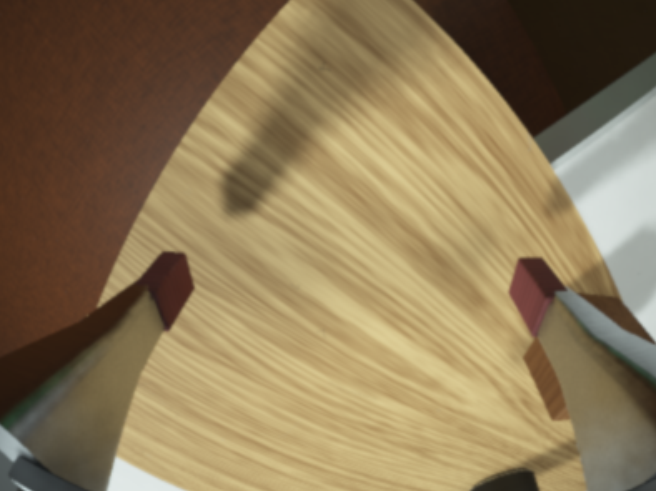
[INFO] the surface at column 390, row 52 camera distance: 0.09 metres
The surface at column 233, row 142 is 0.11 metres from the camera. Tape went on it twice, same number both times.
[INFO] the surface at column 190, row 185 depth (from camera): 0.12 metres
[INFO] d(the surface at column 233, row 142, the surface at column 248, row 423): 0.17 metres
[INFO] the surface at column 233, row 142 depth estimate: 0.11 metres
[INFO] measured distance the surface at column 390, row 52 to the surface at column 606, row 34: 0.63 metres
